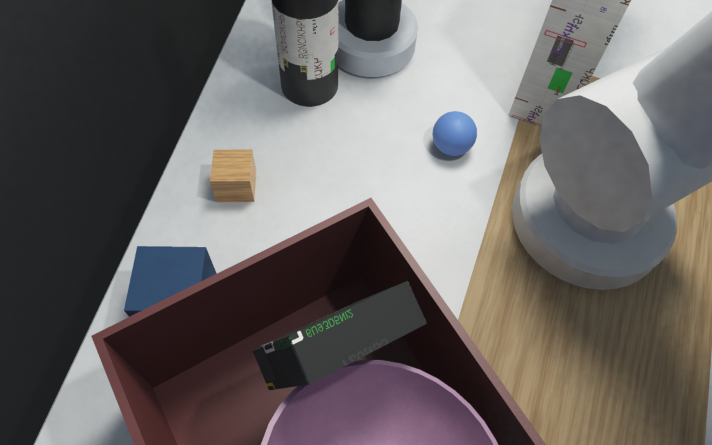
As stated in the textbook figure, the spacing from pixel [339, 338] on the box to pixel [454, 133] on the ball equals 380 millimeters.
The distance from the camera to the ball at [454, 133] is 733 millimeters.
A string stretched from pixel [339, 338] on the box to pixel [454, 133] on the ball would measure 380 millimeters.
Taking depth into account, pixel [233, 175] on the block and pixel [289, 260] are 188 millimeters apart.
